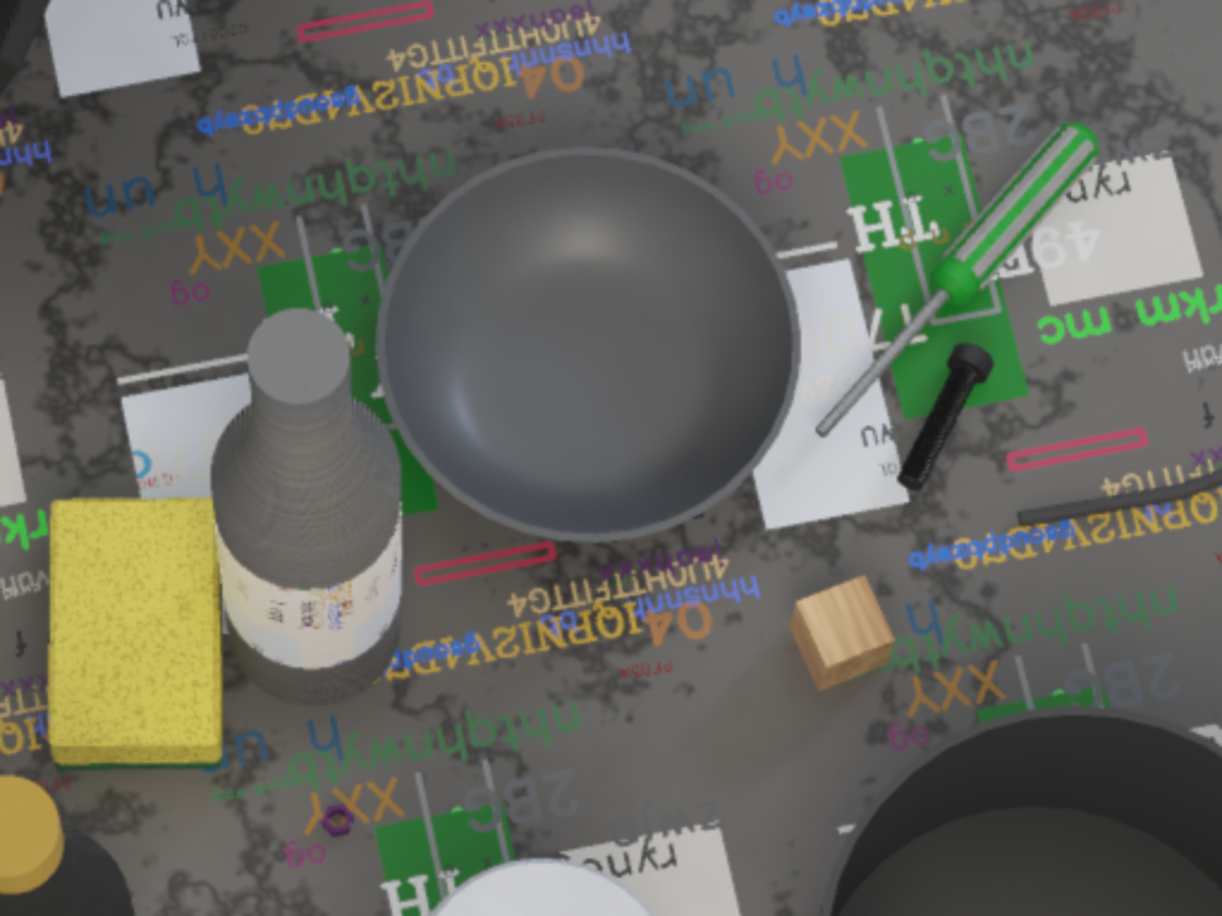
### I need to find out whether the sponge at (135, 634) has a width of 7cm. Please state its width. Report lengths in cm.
6cm

